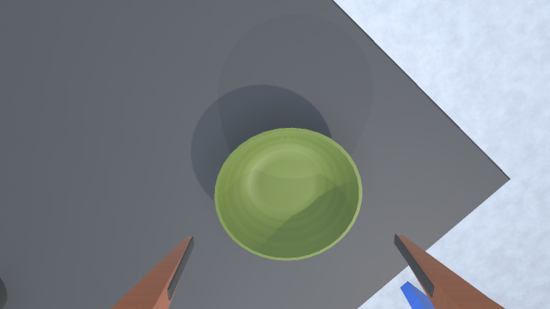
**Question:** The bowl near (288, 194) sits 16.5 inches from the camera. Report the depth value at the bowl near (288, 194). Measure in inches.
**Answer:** 16.5 inches.

